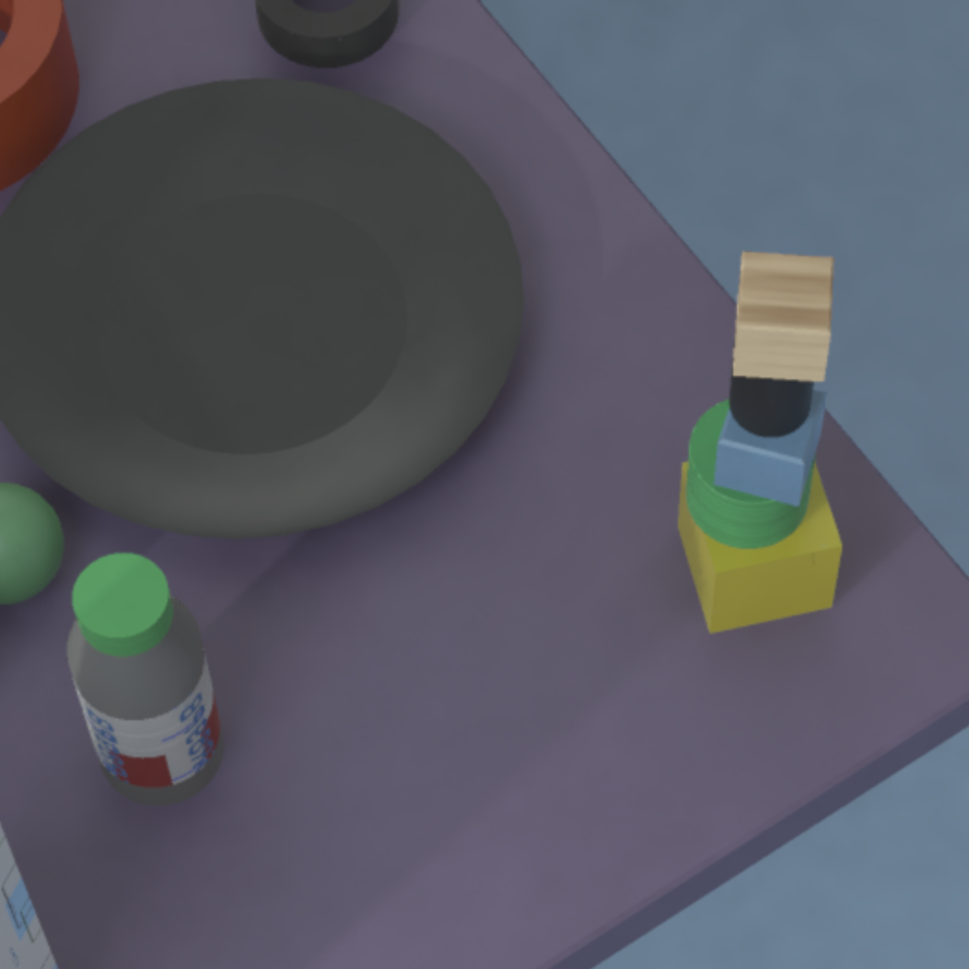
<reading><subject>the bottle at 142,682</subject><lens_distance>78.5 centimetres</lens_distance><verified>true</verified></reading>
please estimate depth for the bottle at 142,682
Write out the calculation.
Distance = 78.5 cm (from the question)
Answer: 78.5 cm
